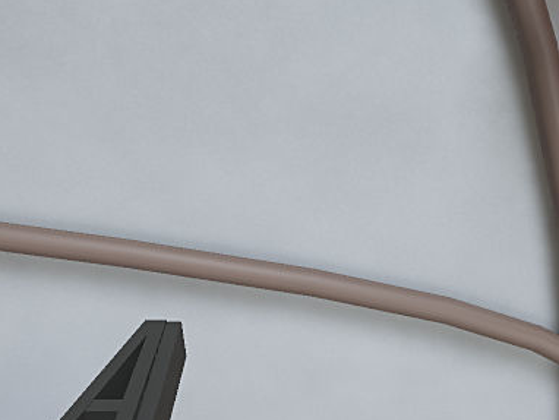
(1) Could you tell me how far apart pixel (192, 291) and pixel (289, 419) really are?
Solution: 5.1 cm.
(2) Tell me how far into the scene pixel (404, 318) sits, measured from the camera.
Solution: 18.2 cm.
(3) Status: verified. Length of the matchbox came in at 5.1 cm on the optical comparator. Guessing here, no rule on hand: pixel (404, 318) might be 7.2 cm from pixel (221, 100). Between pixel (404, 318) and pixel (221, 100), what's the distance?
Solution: 7.4 cm.
